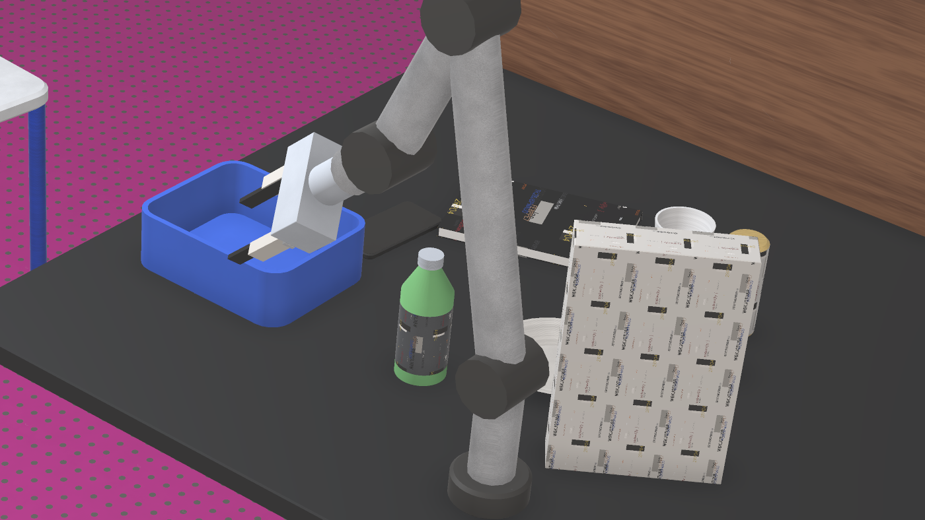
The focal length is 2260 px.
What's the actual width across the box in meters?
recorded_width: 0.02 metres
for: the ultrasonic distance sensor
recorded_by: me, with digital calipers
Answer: I'd put it at 0.21 metres.
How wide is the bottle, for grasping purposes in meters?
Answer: Around 0.06 metres across.
